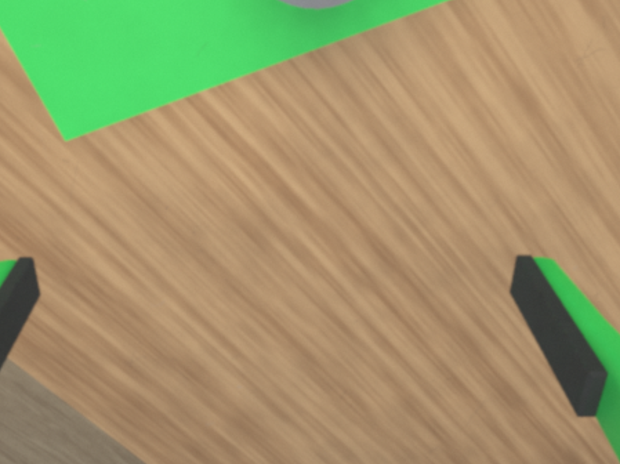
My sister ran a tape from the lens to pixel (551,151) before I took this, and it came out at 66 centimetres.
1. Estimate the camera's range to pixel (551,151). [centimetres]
It's 66 centimetres away.
